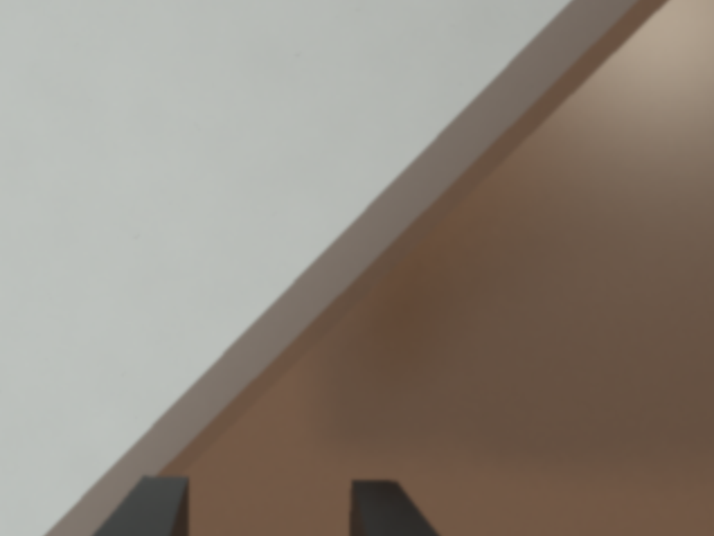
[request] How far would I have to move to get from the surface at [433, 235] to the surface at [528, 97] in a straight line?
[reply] About 2 cm.
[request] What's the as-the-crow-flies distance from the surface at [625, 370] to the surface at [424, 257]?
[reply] About 2.9 cm.
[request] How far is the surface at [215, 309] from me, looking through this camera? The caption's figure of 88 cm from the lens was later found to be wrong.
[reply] About 91.8 cm.
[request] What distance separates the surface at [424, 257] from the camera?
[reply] About 13.3 cm.
